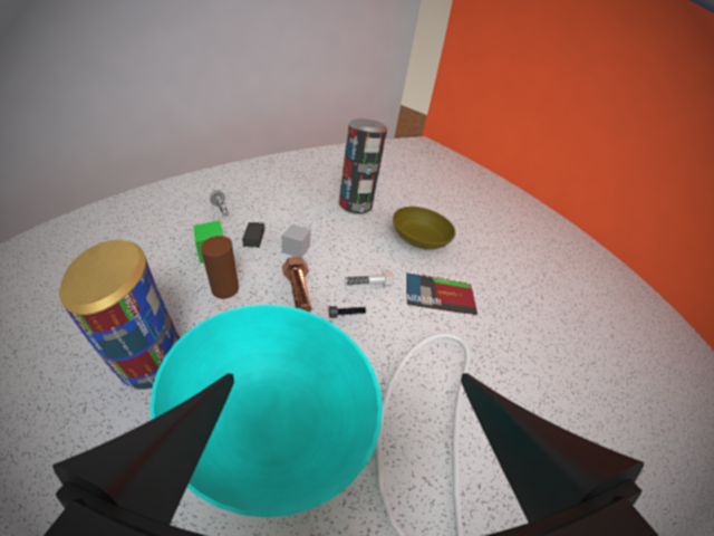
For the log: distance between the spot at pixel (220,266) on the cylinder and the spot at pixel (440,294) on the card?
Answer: 240 millimetres.
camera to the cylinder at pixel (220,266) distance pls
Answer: 270 millimetres.
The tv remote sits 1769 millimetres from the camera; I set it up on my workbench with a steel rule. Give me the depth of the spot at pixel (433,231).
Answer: 438 millimetres.
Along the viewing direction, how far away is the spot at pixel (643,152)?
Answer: 391 millimetres.
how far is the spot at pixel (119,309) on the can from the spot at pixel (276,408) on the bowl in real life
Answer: 138 millimetres.
